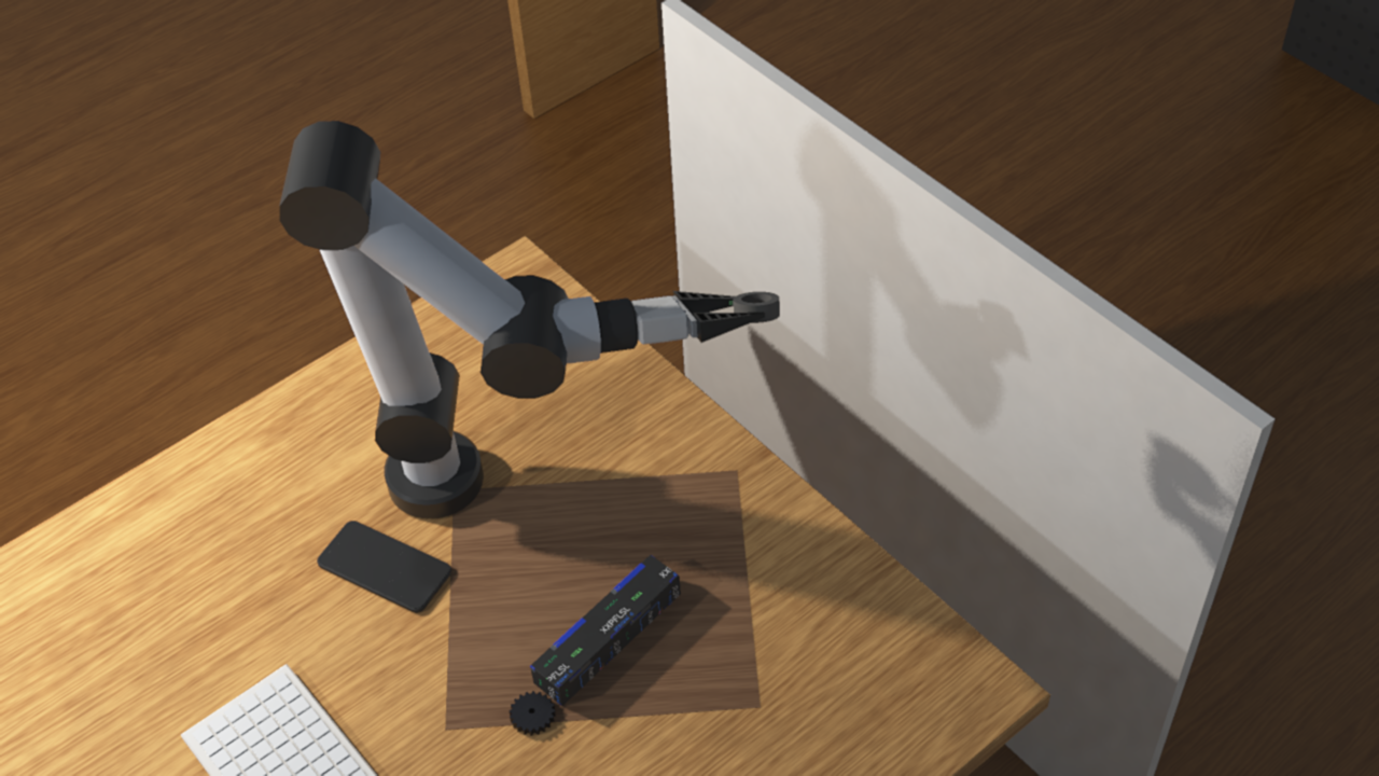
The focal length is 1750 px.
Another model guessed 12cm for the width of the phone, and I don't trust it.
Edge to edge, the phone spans 7cm.
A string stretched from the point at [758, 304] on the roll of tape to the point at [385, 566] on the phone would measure 53cm.
